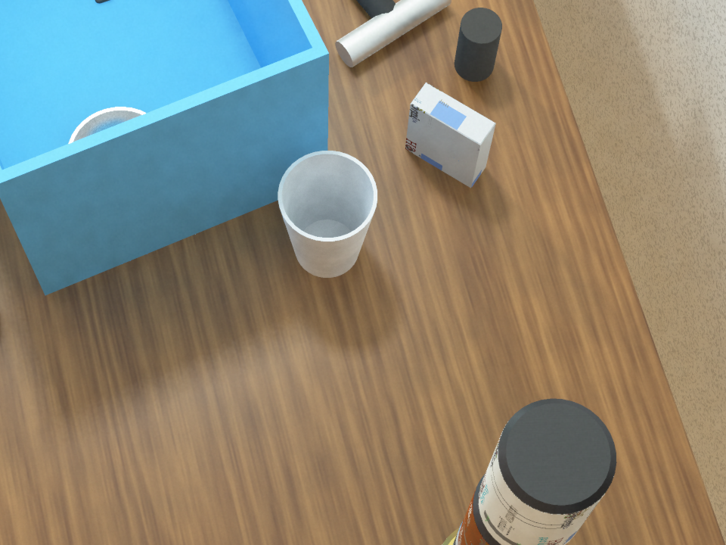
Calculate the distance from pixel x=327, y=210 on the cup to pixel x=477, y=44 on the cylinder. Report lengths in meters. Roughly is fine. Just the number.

0.19

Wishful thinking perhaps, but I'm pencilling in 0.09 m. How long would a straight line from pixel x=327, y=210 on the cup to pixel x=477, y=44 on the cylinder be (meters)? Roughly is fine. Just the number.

0.19

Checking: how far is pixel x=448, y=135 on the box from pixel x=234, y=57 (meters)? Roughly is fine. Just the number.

0.22

